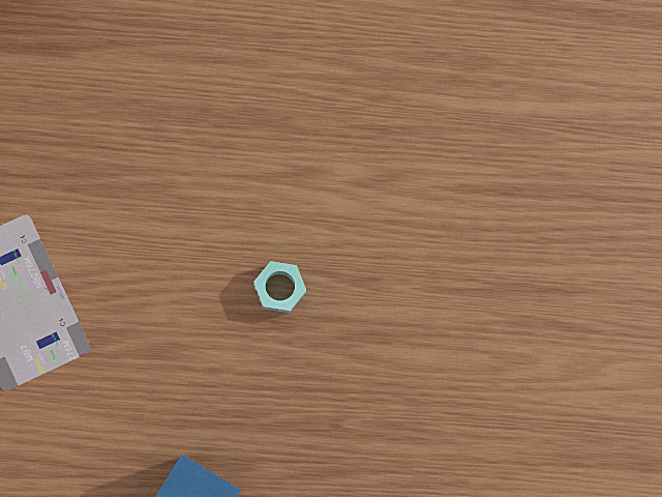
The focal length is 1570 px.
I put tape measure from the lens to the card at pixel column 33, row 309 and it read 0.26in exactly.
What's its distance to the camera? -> Roughly 34.5in. The 0.26in figure must have the wrong number or unit.
